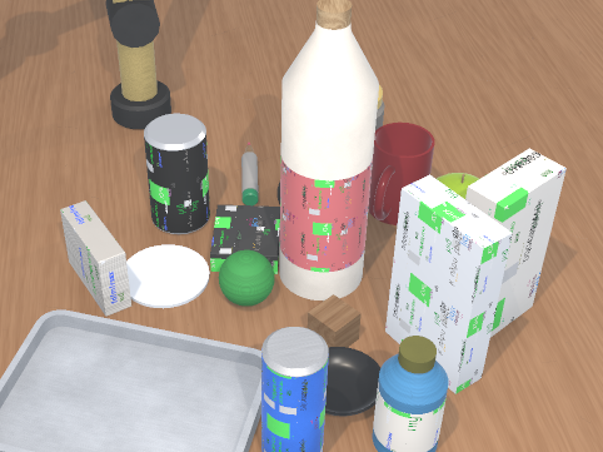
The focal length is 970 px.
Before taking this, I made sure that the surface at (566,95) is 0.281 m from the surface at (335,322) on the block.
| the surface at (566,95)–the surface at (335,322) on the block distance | 0.281 m |
